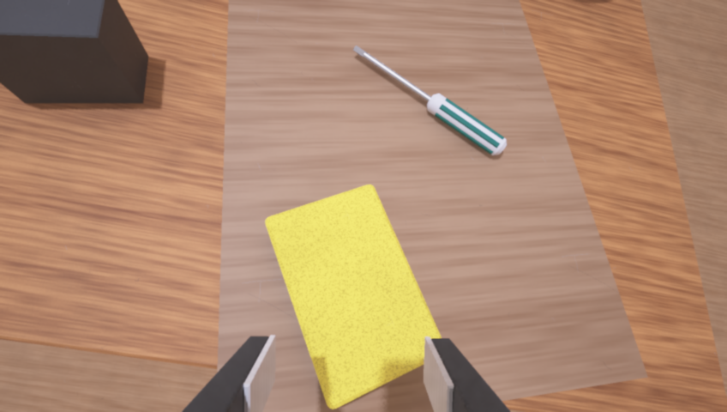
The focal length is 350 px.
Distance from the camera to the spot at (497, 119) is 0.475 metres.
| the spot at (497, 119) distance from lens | 0.475 metres |
